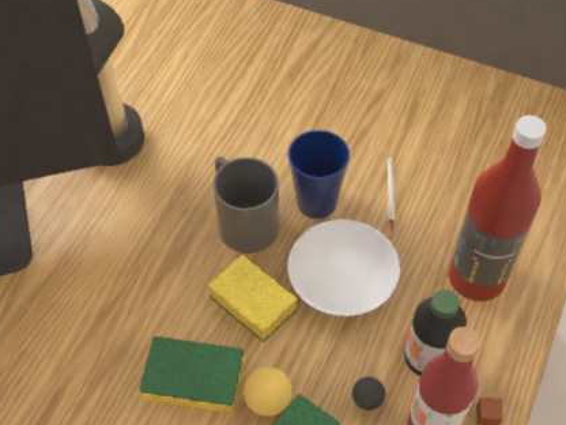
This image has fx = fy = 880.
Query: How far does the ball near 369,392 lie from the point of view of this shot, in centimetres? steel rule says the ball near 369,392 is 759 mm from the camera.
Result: 75.9 centimeters
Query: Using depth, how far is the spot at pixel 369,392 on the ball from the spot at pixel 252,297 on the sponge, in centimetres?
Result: 14.3 centimeters
